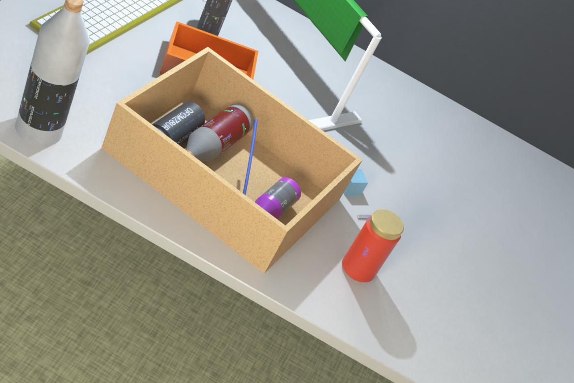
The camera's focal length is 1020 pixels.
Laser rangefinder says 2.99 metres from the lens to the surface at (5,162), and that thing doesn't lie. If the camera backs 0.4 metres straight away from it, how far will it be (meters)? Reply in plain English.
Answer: That comes to 3.39 metres.
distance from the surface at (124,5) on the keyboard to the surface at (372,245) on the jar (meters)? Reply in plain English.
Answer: Taking depth into account, the surface at (124,5) on the keyboard and the surface at (372,245) on the jar are 0.83 metres apart.
